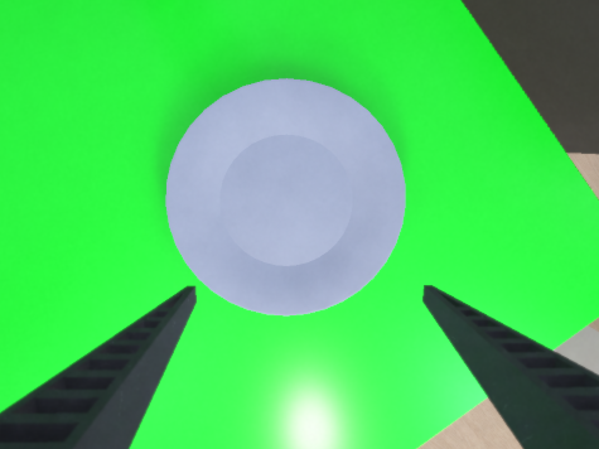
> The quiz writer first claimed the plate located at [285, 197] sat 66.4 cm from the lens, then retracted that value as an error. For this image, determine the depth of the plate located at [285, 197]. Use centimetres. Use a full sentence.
The plate located at [285, 197] sits 42.1 cm from the camera.
